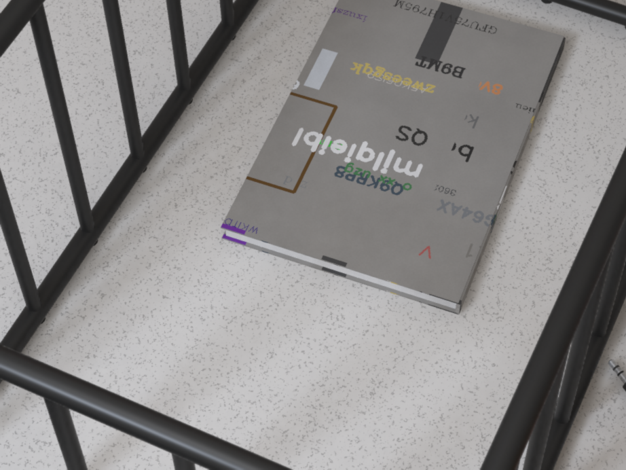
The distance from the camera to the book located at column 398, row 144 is 788 mm.
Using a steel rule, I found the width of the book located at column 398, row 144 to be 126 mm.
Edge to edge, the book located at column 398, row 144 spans 126 mm.
